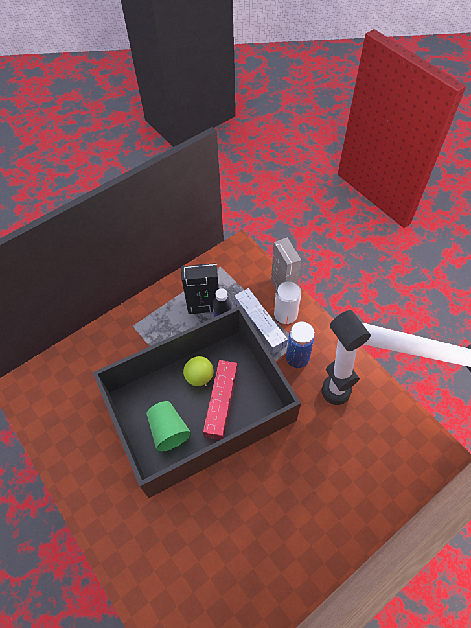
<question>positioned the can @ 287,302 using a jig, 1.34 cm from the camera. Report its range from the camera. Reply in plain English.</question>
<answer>Roughly 1.34 m. The 1.34 cm figure must have the wrong number or unit.</answer>
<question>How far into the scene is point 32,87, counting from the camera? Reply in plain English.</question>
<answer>That's 3.01 m.</answer>
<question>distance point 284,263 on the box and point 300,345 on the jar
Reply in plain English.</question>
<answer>About 0.22 m apart.</answer>
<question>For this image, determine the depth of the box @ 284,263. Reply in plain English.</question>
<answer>Roughly 1.34 m.</answer>
